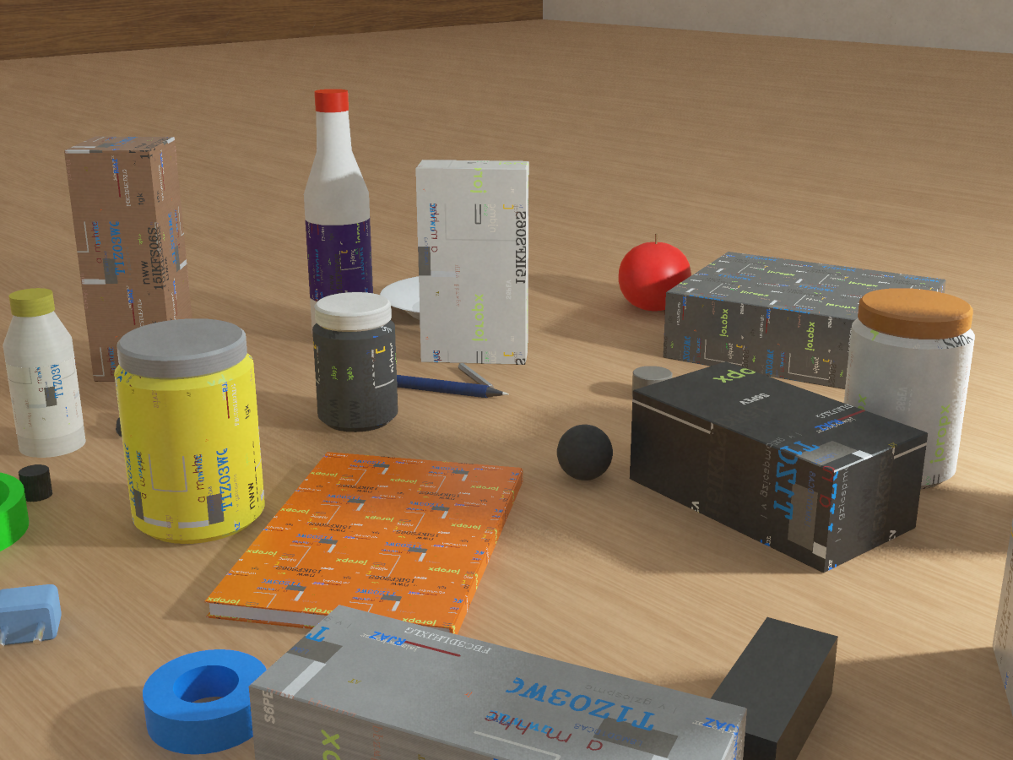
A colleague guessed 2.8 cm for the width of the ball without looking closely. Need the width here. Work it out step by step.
Distance ~ 85.1 cm
Edge pixels: (557, 452), (612, 452)
Apparent size = 612 - 557 = 55 px
Focal length ~ 1210 px
True size = distance * apparent size / focal length = 85.1 * 55 / 1210 = 3.9 cm
